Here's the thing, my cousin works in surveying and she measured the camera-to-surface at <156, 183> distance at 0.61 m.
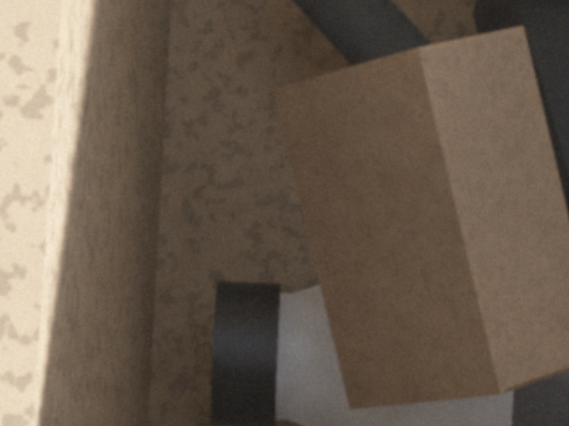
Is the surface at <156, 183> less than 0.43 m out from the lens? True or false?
false
